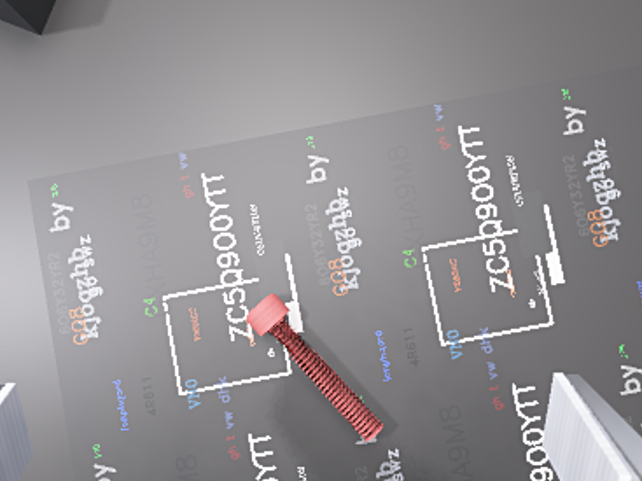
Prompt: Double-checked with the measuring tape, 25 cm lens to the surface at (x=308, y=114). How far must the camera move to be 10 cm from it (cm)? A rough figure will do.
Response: 15 cm.

